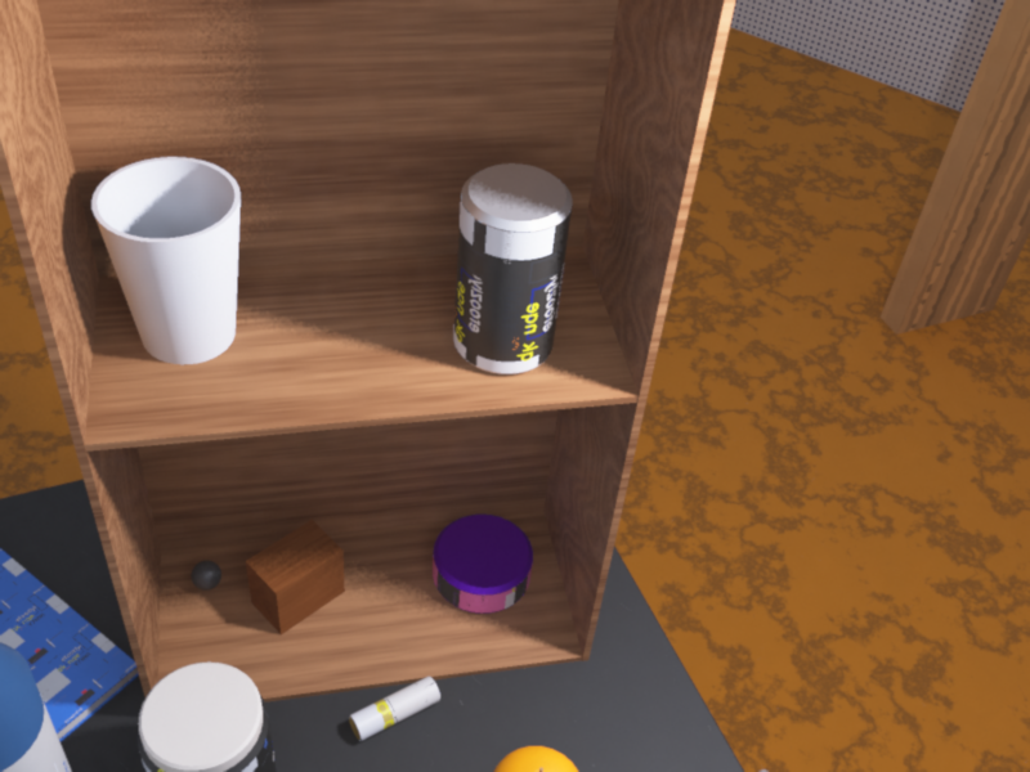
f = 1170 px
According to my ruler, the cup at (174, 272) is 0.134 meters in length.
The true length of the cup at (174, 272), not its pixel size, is 0.134 meters.
